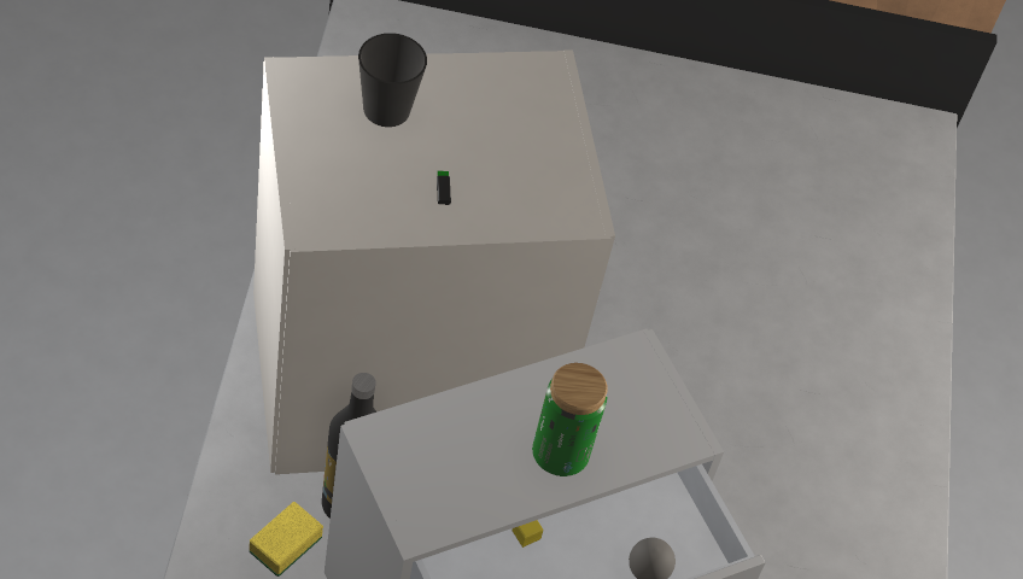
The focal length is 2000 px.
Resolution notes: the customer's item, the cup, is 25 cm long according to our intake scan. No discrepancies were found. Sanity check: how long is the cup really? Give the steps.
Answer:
Actual size: about 25.0 cm (given)
Answer: 25.0 cm
